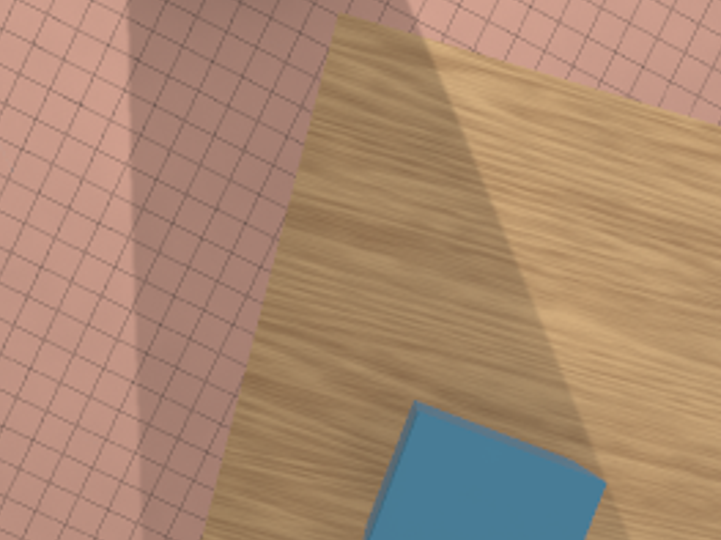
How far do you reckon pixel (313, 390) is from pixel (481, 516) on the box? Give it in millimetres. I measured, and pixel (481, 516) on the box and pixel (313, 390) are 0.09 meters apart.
90 mm

